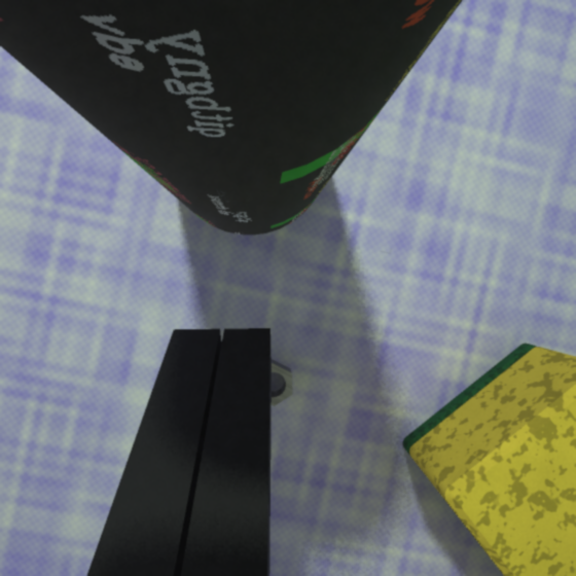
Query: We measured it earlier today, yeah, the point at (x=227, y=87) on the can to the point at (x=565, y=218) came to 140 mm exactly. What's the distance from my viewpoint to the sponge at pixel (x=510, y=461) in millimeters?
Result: about 97 mm
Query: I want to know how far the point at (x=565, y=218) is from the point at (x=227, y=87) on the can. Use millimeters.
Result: 140 mm
